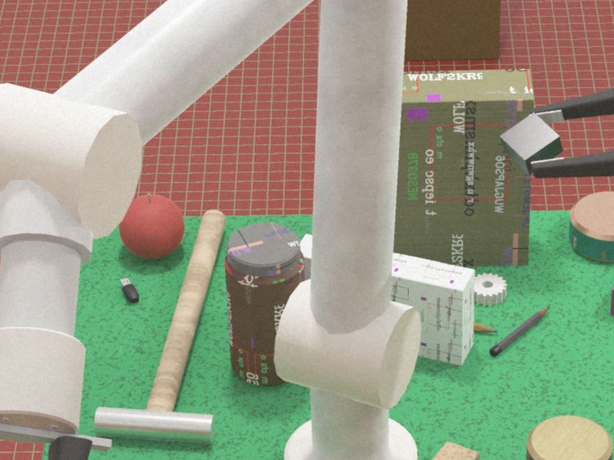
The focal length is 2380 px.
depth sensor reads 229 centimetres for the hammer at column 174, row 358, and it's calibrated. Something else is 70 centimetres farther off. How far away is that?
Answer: 299 centimetres
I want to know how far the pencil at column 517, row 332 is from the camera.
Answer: about 233 centimetres
